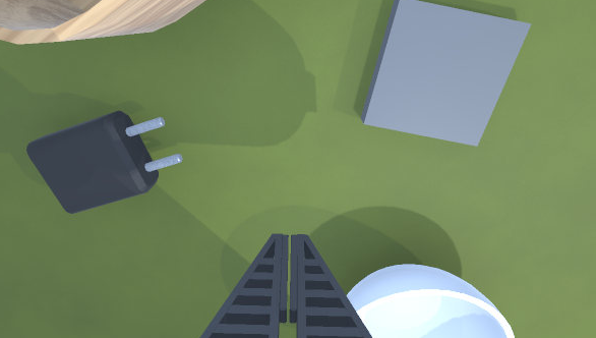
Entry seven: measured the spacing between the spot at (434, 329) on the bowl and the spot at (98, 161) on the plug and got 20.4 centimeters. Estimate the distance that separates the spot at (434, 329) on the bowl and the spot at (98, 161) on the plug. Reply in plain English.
The answer is 20.4 centimeters.

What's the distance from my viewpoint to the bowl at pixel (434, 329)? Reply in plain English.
Depth: 20 centimeters.

